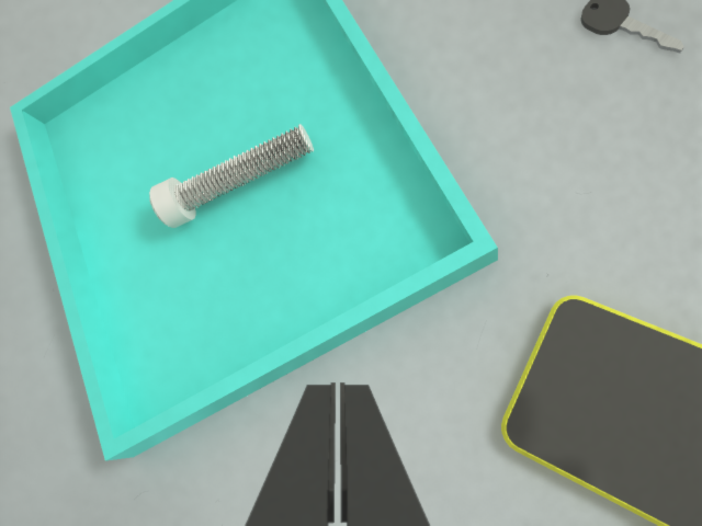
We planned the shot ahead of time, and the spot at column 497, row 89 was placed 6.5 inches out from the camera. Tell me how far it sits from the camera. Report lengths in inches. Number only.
6.5
